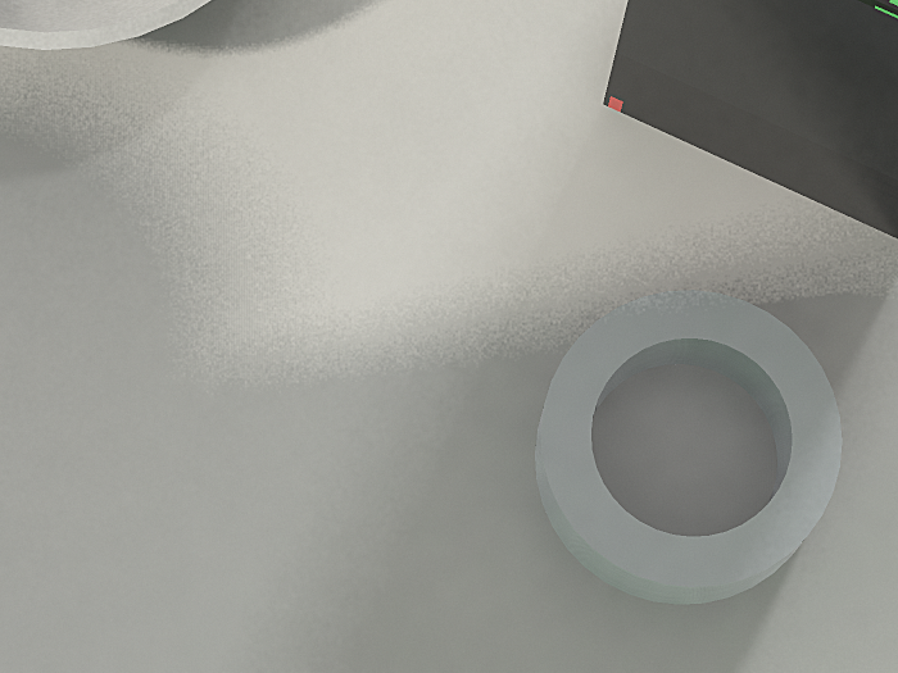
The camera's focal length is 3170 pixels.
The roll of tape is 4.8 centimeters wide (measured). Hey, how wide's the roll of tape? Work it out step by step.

True size = 4.8 cm, as given
No estimate is needed, so the answer is 4.8 cm.
